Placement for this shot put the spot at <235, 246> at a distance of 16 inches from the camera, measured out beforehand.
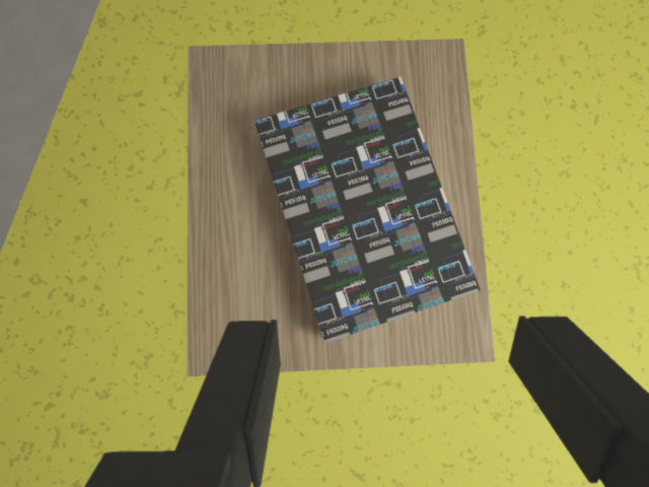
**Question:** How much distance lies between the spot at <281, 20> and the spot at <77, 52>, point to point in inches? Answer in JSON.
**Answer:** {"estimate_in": 58.4}

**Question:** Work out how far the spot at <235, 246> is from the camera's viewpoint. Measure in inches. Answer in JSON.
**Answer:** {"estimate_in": 16}

